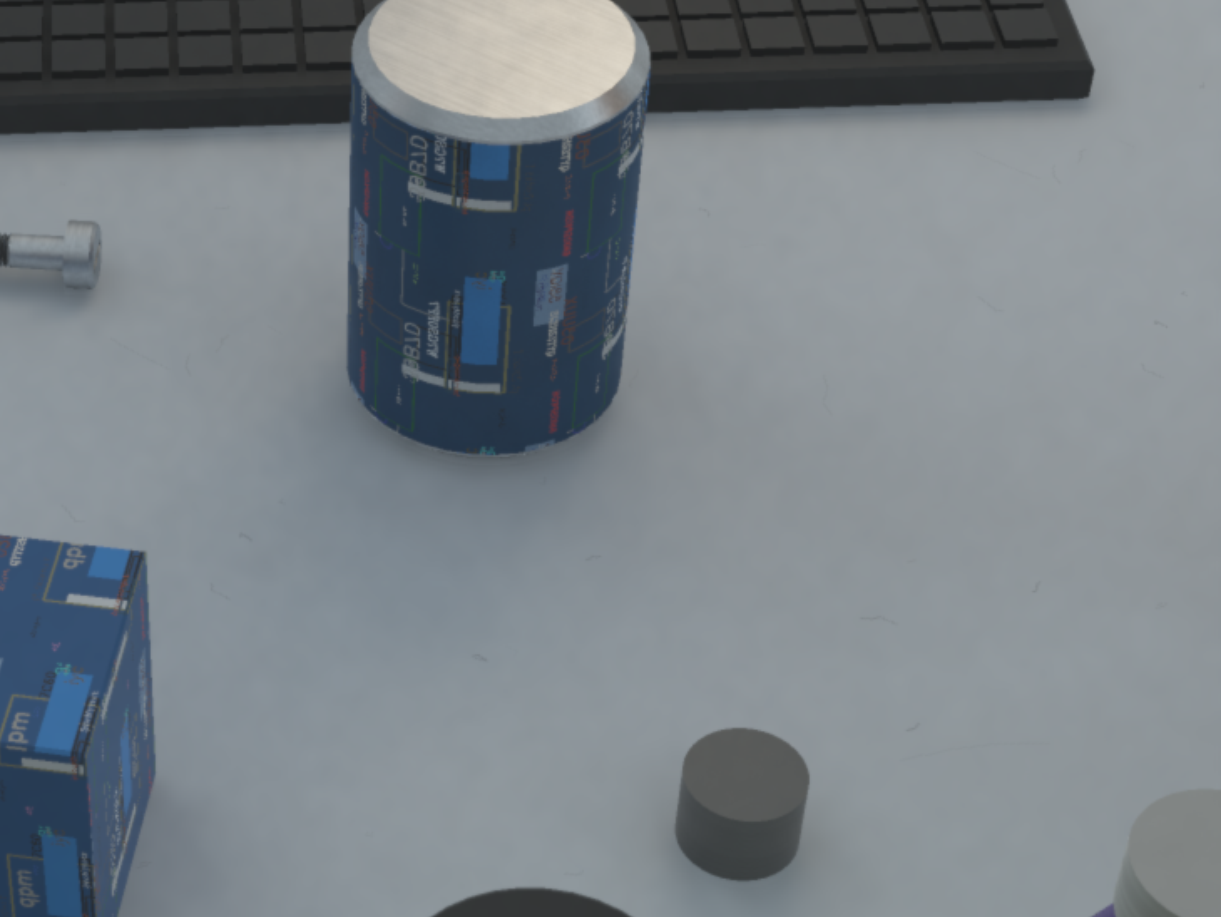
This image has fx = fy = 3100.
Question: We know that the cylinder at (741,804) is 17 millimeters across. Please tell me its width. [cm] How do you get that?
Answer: Physical span = 1.7 cm (as stated)
So the width is 1.7 cm.
